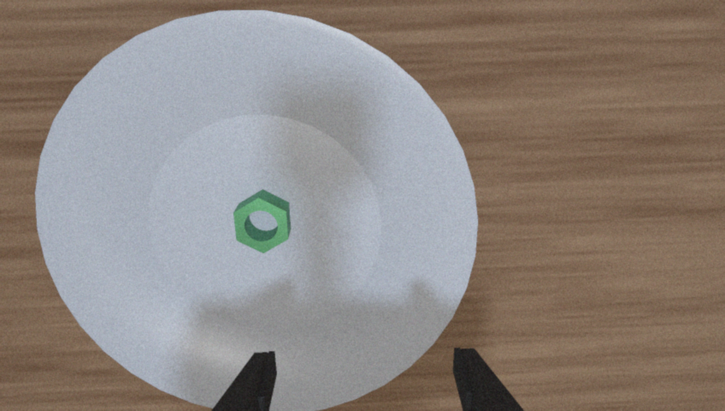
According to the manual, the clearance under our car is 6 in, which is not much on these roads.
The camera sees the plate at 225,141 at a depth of 7 in.
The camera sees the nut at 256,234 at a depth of 8 in.
